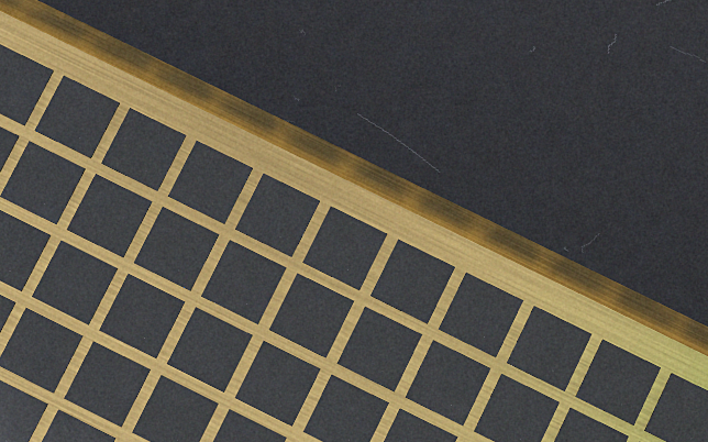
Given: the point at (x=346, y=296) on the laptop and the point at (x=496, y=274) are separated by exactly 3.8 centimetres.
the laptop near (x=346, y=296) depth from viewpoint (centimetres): 35.7
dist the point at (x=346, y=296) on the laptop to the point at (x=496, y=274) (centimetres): 3.8
